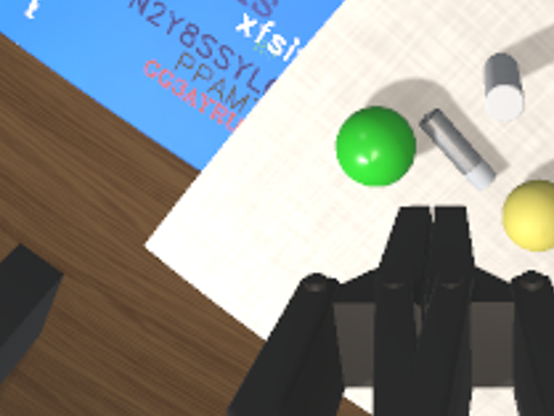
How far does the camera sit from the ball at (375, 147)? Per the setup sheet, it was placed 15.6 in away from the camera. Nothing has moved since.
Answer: 15.6 in from the camera.
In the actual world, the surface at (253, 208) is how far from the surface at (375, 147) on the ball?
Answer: It comes to 4.7 in.
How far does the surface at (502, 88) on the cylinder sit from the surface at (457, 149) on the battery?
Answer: Straight line: 3 in.
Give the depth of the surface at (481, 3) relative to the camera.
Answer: That's 15.3 in.
